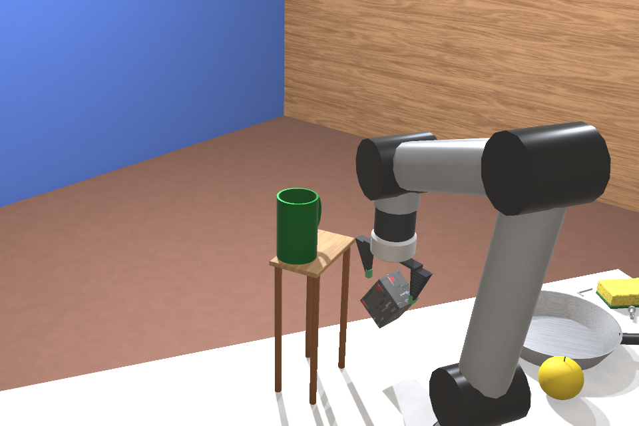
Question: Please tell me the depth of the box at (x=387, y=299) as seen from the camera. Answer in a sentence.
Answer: The camera is 129.1 cm from the box at (x=387, y=299).

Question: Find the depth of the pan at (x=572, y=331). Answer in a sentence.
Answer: Its depth is about 146.7 cm.

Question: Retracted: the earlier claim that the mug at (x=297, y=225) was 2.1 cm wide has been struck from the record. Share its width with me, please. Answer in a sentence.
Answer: I'd estimate 6.3 cm.

